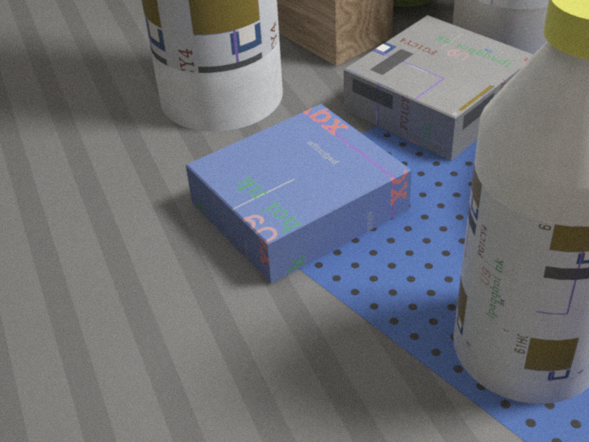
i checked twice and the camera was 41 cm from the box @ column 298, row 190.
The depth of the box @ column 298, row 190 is 41 cm.
